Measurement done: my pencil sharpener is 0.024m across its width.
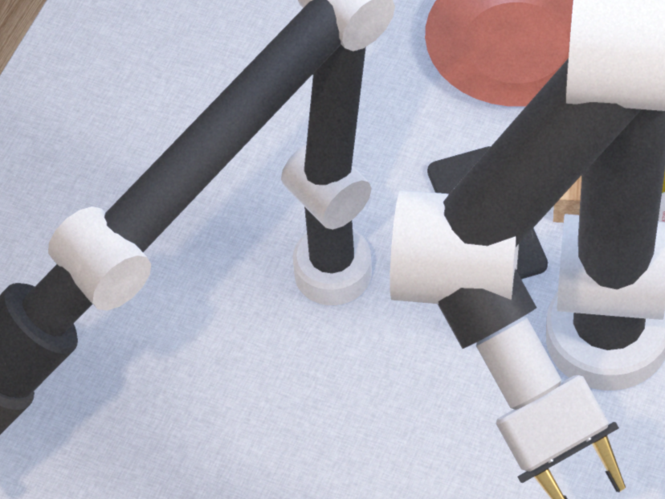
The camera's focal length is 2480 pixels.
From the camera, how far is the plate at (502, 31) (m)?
About 2.49m.
